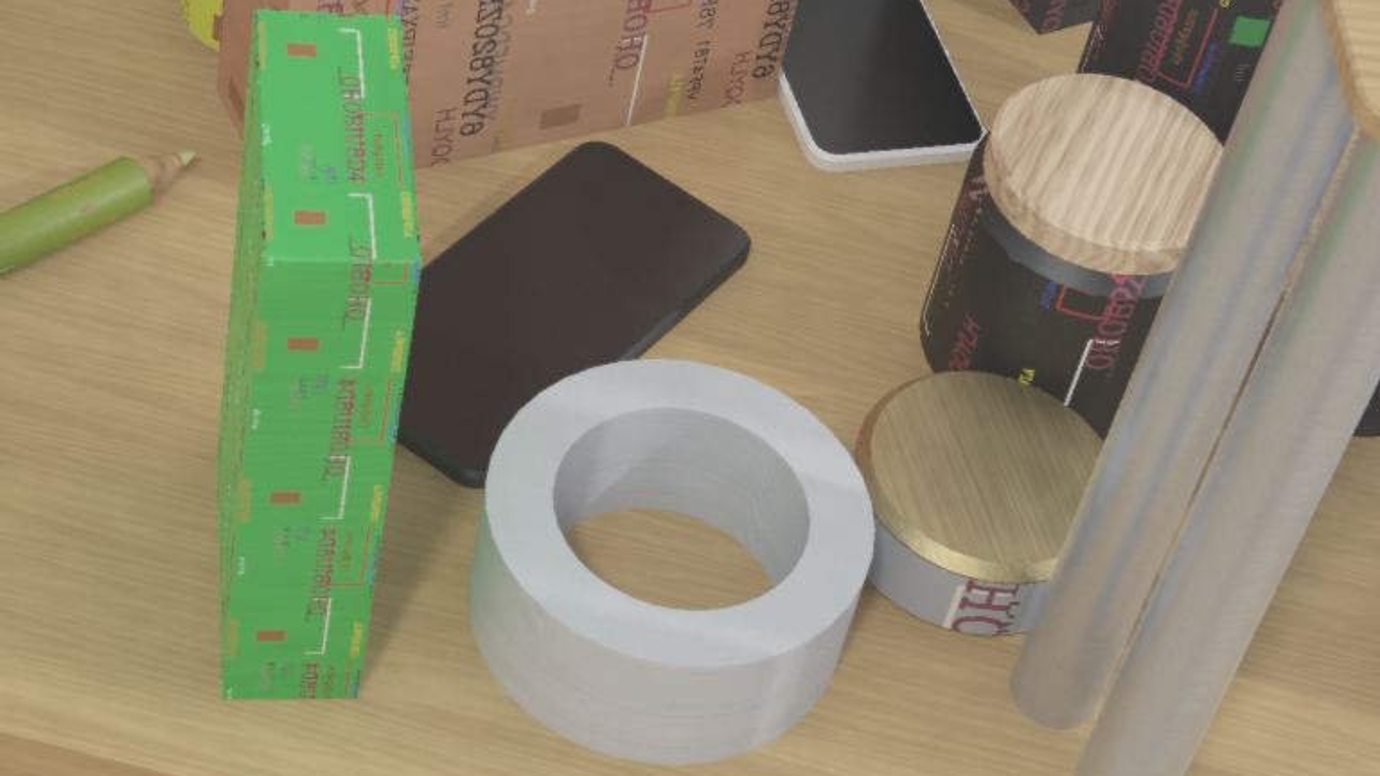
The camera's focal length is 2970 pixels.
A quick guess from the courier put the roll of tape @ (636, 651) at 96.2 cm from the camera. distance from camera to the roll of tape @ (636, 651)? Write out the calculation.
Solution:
Real size ≈ 11.0 cm
Edges: (484, 501), (849, 622)
Size in pixels = √((849 − 484)² + (622 − 501)²) = 385 px
Depth = focal length × real size ÷ size in pixels = 2970 × 11.0 ÷ 385 = 84.9 cm
